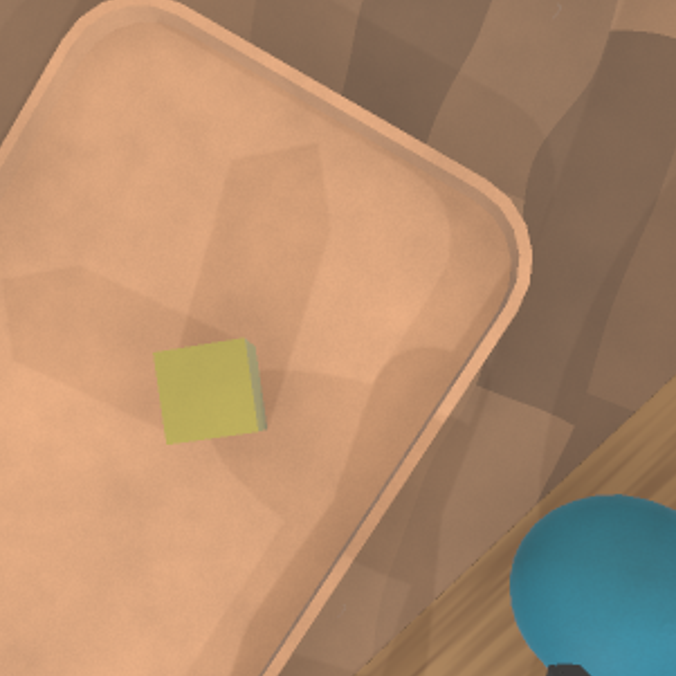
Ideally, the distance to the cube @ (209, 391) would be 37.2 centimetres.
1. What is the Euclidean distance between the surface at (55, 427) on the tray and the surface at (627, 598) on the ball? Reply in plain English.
Straight-line distance, the surface at (55, 427) on the tray to the surface at (627, 598) on the ball: 18 centimetres.
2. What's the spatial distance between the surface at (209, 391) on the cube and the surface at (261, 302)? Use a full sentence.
The straight-line distance between the surface at (209, 391) on the cube and the surface at (261, 302) is 4.4 centimetres.
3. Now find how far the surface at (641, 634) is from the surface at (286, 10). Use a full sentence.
The 3D distance between the surface at (286, 10) and the surface at (641, 634) comes to 21.7 centimetres.
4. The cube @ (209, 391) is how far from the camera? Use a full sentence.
In camera coordinates, the cube @ (209, 391) has a depth of 19.1 centimetres.
